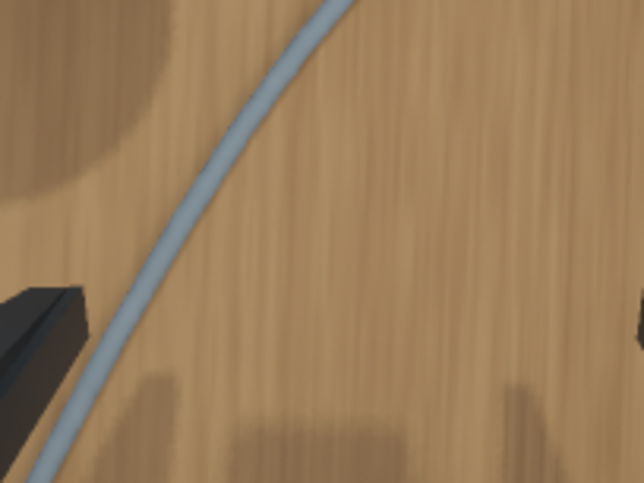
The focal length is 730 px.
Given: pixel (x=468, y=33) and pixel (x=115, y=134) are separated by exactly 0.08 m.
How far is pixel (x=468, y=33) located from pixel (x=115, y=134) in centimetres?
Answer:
According to the information above, 8 centimeters.
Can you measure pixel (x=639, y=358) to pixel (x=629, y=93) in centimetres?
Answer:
I get 6.3 centimeters.
